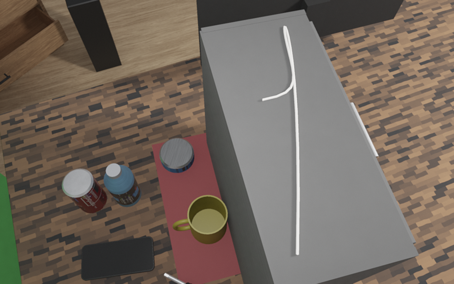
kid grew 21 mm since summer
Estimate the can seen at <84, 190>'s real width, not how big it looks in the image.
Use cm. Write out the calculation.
Distance from the camera ~ 83.3 cm
Edges: (74, 201), (96, 180)
Size in pixels = sqrt((96 - 74)**2 + (201 - 180)**2) = 30 px
Focal length ~ 390 px
Actual size = distance from the camera * size in pixels / focal length = 83.3 * 30 / 390 = 6.4 cm
